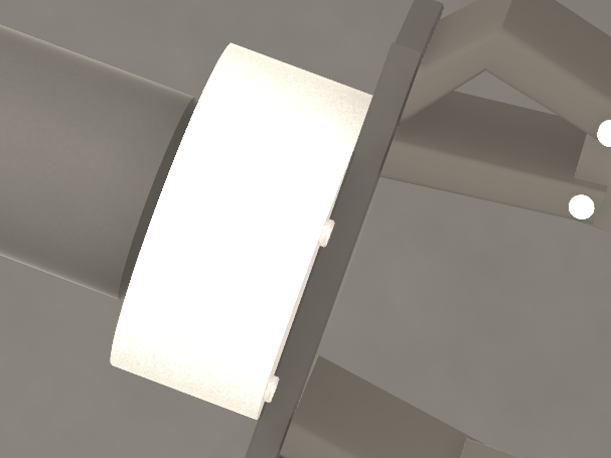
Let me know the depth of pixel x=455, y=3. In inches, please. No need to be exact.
~82 in.
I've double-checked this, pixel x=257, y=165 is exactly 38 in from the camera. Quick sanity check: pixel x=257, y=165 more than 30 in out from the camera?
Yes.
